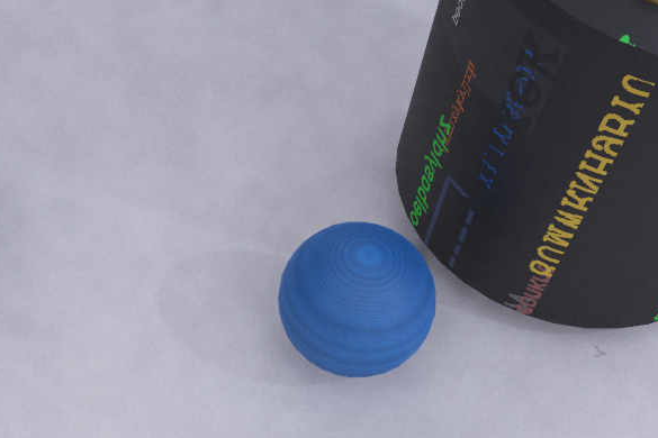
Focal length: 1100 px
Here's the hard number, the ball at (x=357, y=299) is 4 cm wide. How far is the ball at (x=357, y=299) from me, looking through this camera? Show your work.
Real size = 4.0 cm (your figure)
Edge pixels: (302, 354), (412, 245)
Size in pixels = √((412 - 302)² + (354 - 245)²) = 155 px
Depth = focal length · real size / size in pixels = 1100 · 4.0 / 155 = 28.4 cm
